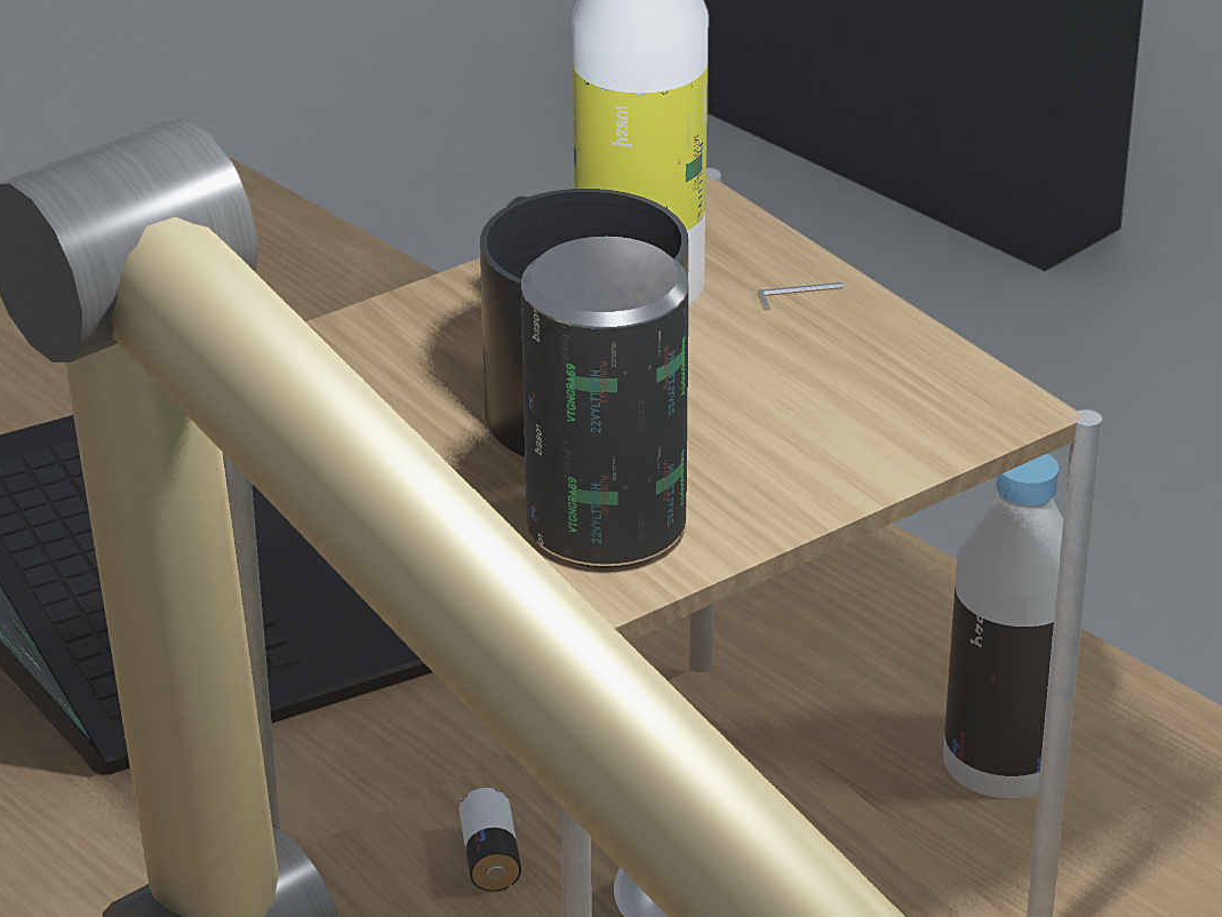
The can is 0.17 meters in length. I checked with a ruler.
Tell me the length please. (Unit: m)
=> 0.17 meters
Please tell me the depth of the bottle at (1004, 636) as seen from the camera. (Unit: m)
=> 2 meters
